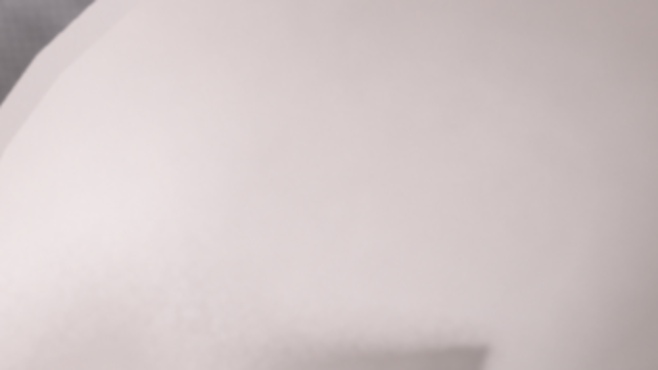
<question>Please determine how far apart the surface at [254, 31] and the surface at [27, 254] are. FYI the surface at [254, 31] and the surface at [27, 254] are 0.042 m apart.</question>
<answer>0.042 m</answer>
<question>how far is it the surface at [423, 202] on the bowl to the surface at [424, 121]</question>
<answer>0.015 m</answer>
